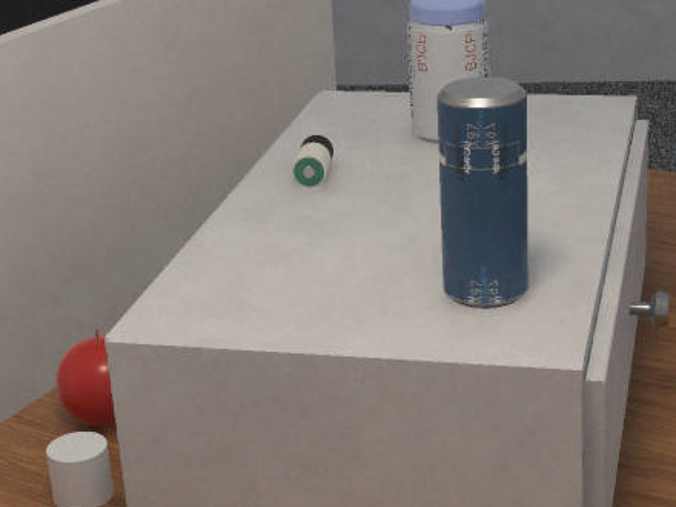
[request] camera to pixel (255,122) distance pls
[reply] 64.2 inches
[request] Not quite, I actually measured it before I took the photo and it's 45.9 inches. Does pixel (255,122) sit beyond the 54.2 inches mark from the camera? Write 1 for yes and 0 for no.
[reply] 0
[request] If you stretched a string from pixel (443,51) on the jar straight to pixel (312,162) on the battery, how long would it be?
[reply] 4.1 inches
